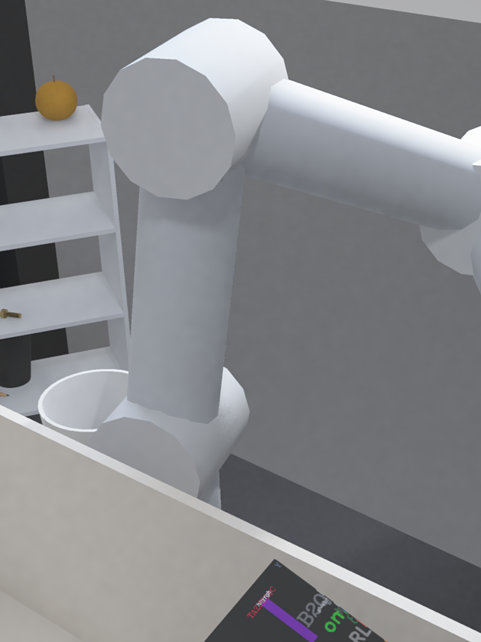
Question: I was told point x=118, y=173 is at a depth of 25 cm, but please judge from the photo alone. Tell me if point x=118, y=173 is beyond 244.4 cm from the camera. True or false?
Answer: True

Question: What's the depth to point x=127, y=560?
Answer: 74.1 cm

